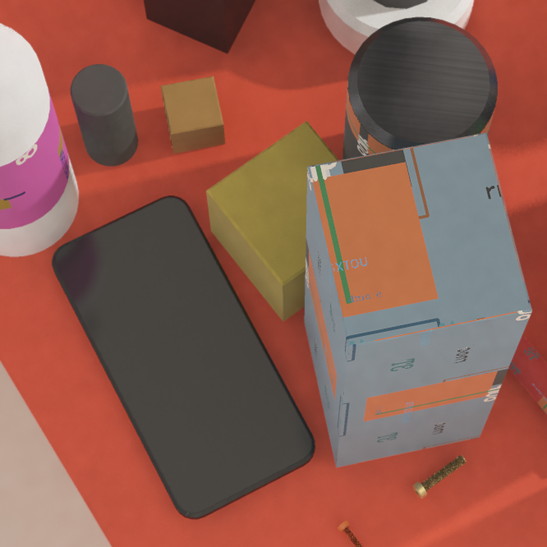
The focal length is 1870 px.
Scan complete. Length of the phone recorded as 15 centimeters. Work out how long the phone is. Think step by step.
Actual size ≈ 15.0 cm (given)
No estimate is needed, so the answer is 15.0 cm.
